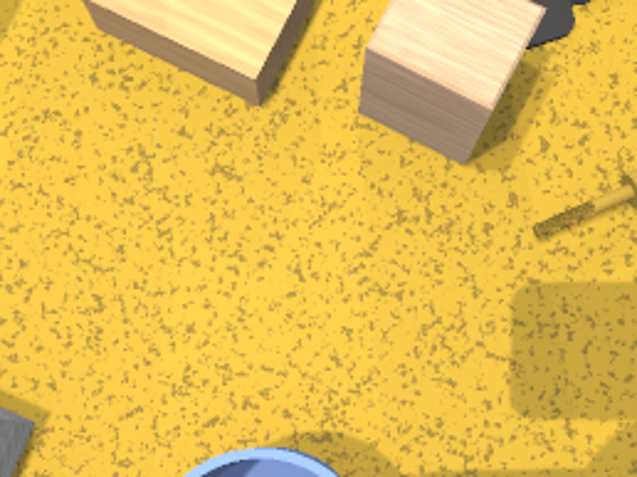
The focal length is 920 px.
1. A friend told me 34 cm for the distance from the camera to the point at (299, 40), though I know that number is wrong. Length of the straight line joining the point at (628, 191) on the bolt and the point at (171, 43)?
18.1 cm.
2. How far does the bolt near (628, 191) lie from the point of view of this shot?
35.7 cm.
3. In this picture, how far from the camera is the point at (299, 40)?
38.2 cm.
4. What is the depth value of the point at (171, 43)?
35.5 cm.
